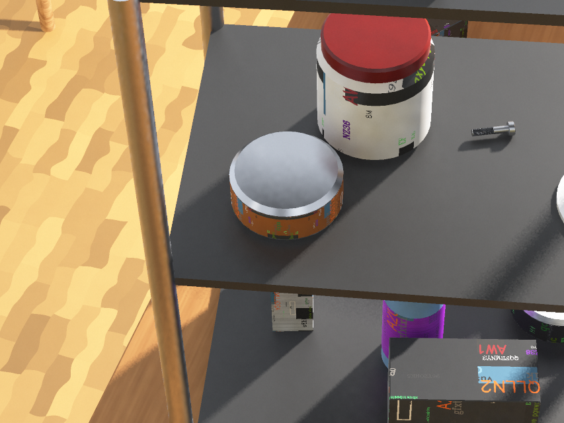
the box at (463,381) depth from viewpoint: 136 centimetres
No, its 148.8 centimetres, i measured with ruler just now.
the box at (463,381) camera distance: 148.8 centimetres
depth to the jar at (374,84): 130.1 centimetres
